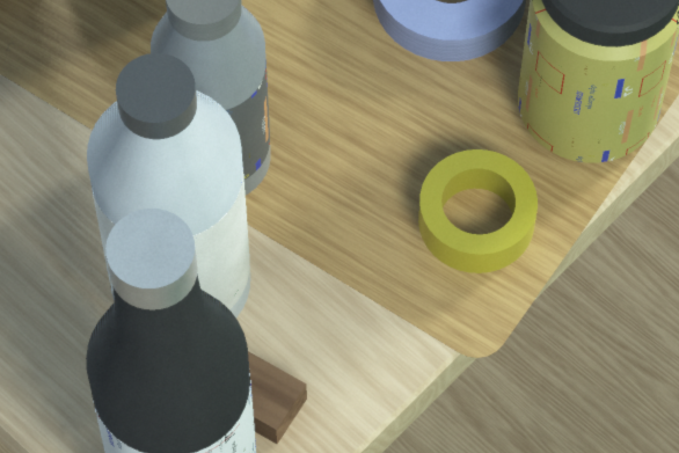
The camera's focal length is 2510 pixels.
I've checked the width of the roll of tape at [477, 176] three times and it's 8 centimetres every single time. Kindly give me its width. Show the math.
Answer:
Actual size = 8.0 cm (given)
No estimate is needed, so the answer is 8.0 cm.
